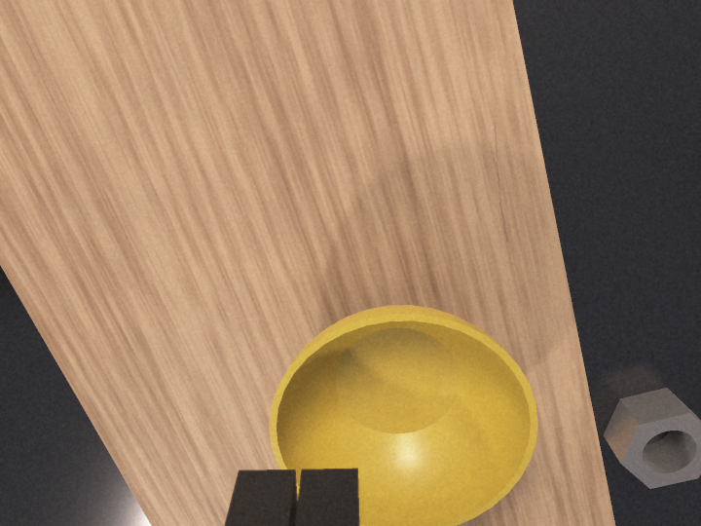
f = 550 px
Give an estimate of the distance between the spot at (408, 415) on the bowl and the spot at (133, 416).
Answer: 0.138m.
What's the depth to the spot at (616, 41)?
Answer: 0.211m.
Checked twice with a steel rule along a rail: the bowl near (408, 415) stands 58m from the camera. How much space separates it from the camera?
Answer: 58m can't be right. It looks like about 0.268m.
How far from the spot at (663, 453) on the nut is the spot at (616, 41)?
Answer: 0.194m.
